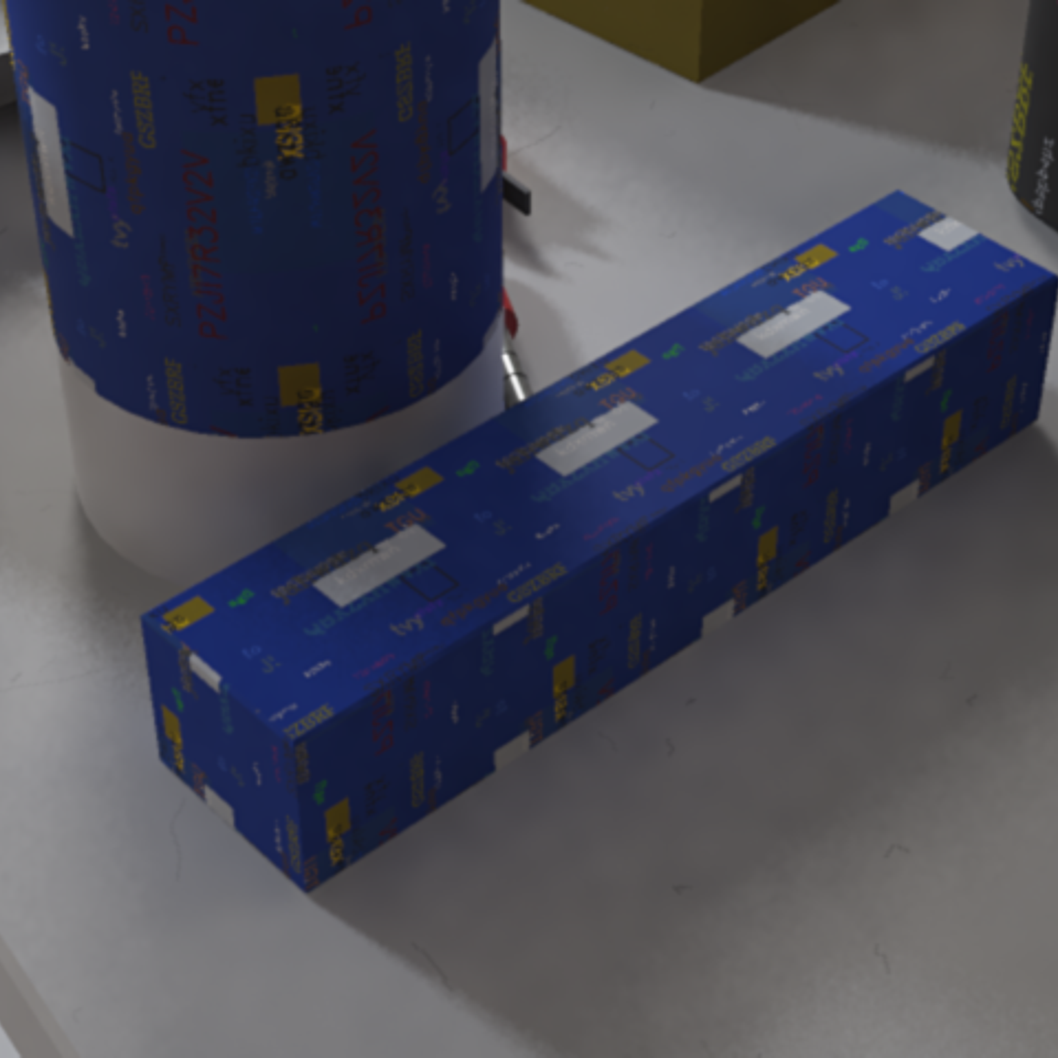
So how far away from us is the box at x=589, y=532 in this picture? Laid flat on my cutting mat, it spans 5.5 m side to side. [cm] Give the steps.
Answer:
5.5 m can't be right, so I'll go by the picture.
Actual size ≈ 5.5 cm
Edge pixels: (531, 397), (691, 645)
Size in pixels = √((691 − 531)² + (645 − 397)²) = 295 px
Focal length ≈ 2580 px
Distance from the camera = focal length × actual size / size in pixels = 2580 × 5.5 / 295 = 48.1 cm
